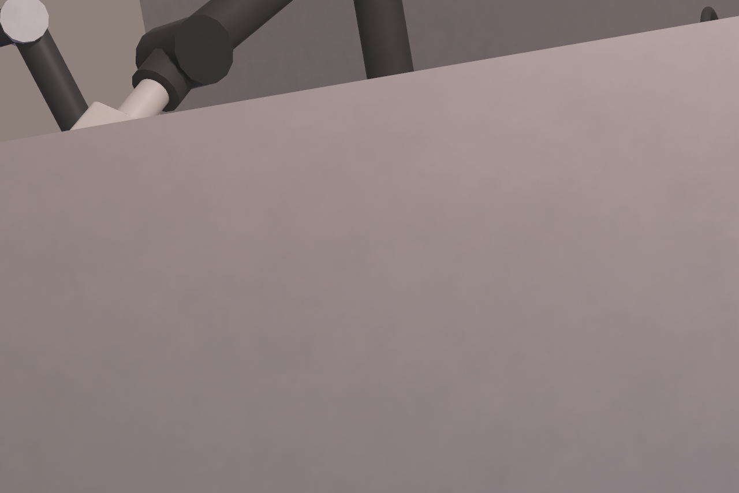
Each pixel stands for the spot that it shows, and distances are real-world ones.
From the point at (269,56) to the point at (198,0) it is 22.8 inches.
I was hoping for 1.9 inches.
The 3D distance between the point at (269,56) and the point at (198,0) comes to 22.8 inches.
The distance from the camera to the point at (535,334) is 37.6 inches.
